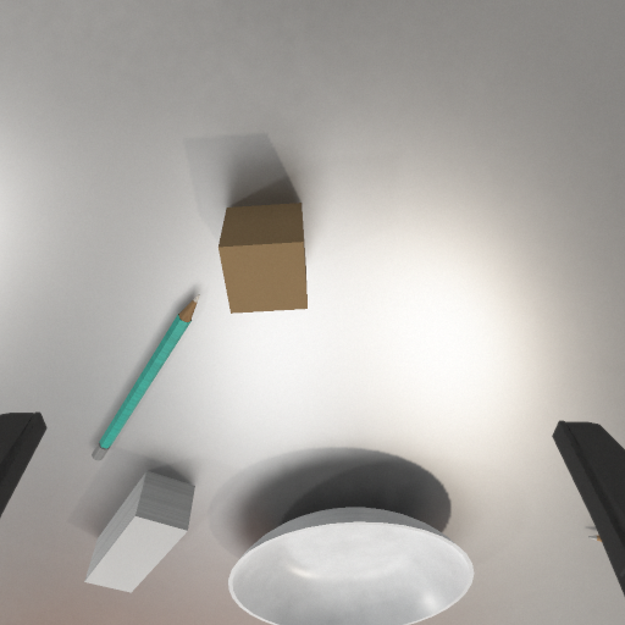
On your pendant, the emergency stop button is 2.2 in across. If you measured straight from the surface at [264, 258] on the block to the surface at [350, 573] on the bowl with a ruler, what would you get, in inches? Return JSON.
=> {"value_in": 13}
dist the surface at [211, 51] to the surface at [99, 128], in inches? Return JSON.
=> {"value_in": 2.1}
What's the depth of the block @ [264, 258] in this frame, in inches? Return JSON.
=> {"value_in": 7.8}
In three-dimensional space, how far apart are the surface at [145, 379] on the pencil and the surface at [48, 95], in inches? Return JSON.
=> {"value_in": 5.7}
